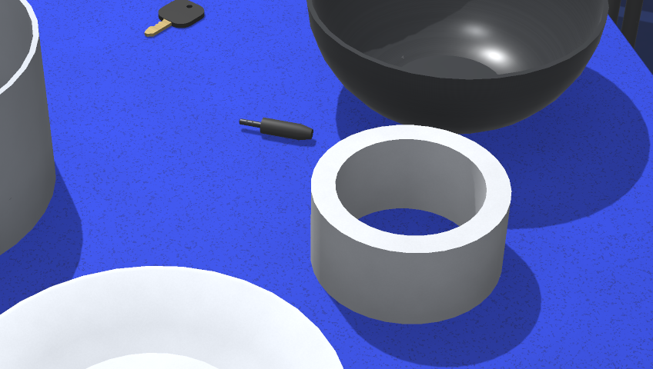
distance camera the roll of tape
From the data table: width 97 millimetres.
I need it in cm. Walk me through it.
Physical size ≈ 9.7 cm (from the question)
Opposite edges: (311, 224), (507, 224)
Apparent size = 507 - 311 = 196 px
Focal length ≈ 1330 px
Depth = focal length × physical size / apparent size = 1330 × 9.7 / 196 = 65.8 cm
